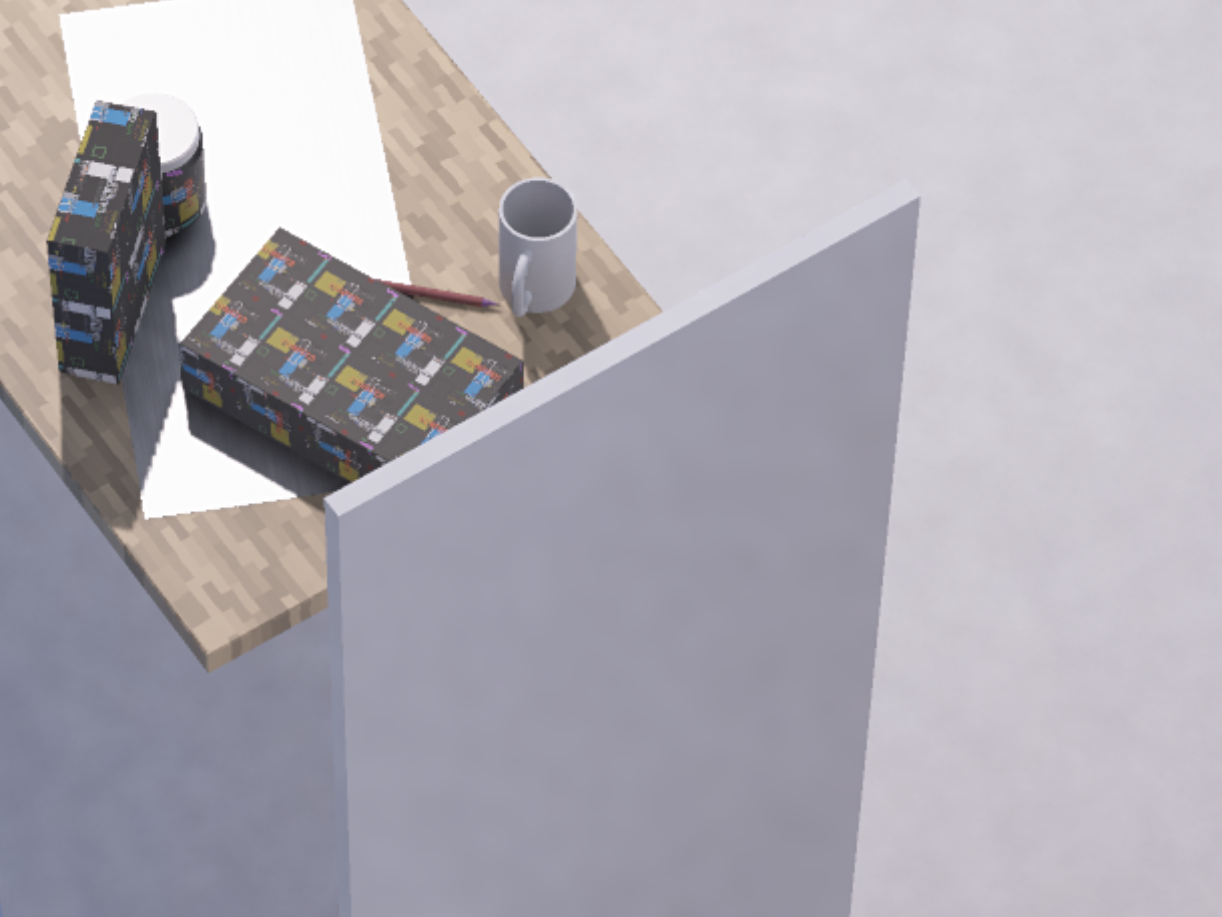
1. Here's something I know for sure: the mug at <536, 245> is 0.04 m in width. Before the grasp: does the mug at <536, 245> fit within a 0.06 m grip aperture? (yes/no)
Yes
